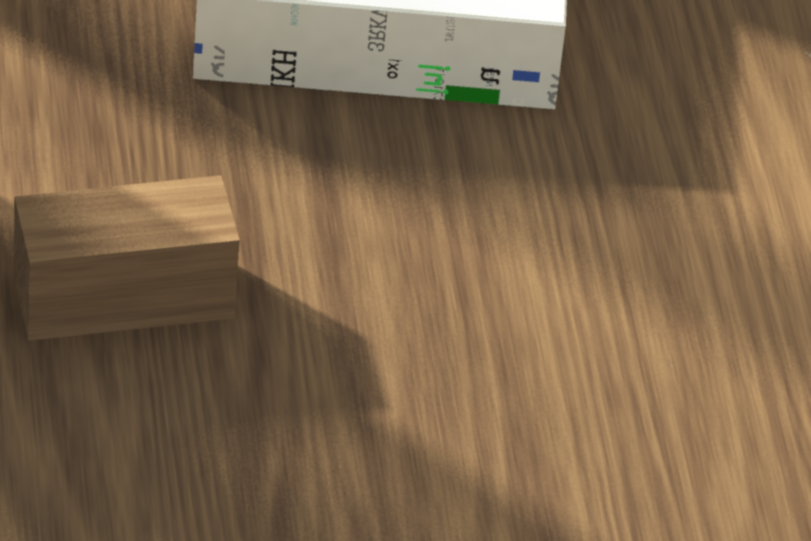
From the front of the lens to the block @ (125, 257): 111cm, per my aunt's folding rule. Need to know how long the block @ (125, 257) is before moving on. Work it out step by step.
Distance from the camera = 111.0 cm, as given
Edge pixels: (13, 269), (238, 246)
Size in the image = √((238 − 13)² + (269 − 246)²) = 226 px
Focal length ≈ 4570 px
Actual size = distance from the camera × size in the image / focal length = 111.0 × 226 / 4570 = 5.5 cm
